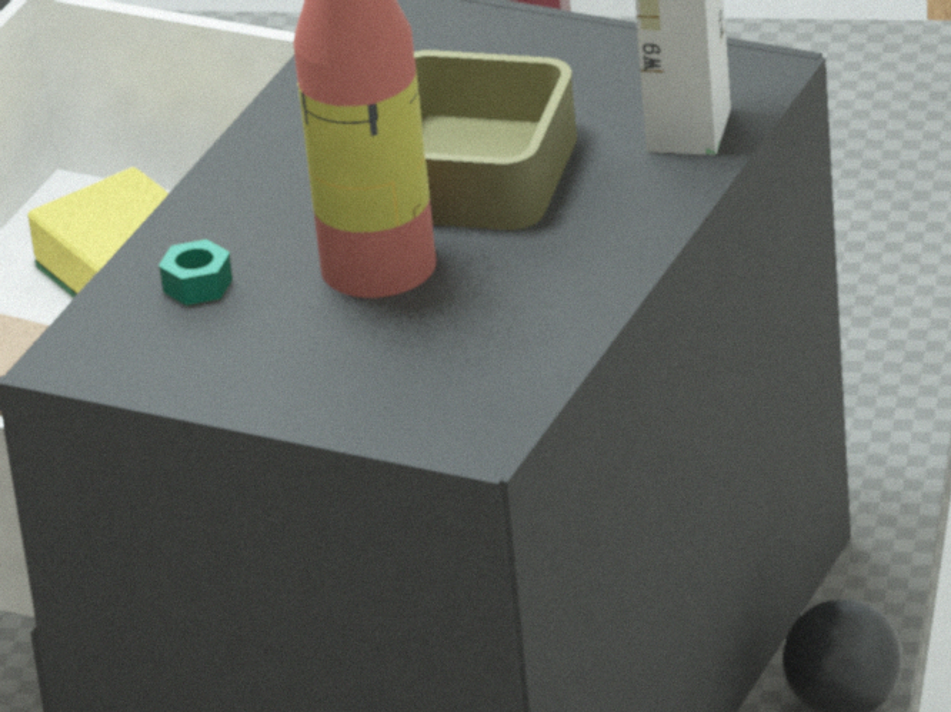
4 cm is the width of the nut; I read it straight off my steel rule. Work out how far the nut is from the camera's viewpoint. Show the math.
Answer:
Physical span = 4.0 cm, as given
Edge pixels: (161, 278), (231, 266)
Span in pixels = sqrt((231 - 161)^2 + (278 - 266)^2) = 71 px
Focal length: about 5230 px
Depth = focal length * physical span / span in pixels = 5230 * 4.0 / 71 = 294.6 cm
